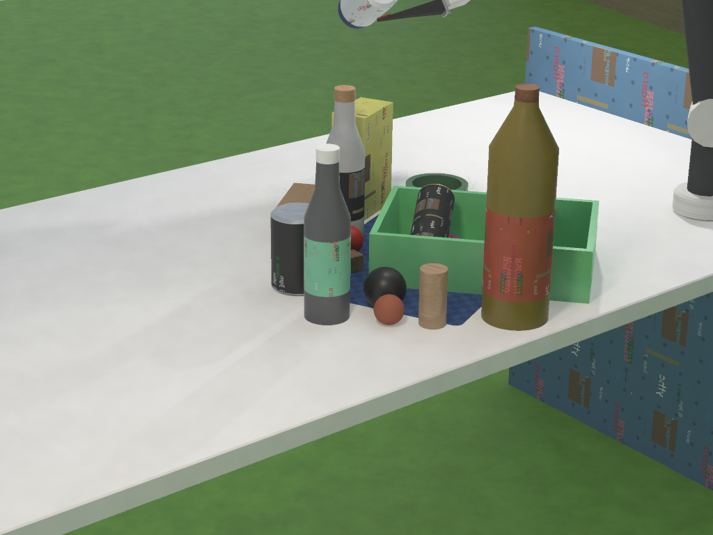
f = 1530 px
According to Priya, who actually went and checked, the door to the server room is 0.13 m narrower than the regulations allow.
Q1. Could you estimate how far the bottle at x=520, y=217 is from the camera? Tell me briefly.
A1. Somewhere near 1.91 m.

